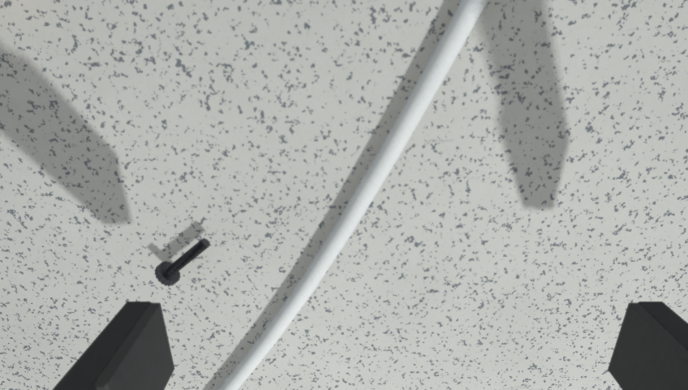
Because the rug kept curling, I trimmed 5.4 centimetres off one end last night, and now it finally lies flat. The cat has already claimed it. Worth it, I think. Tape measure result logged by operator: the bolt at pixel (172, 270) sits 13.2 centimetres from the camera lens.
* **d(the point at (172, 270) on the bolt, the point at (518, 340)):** 12.4 centimetres
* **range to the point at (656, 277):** 14.3 centimetres
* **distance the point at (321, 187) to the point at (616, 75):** 8.8 centimetres
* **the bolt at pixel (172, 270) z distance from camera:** 13.2 centimetres
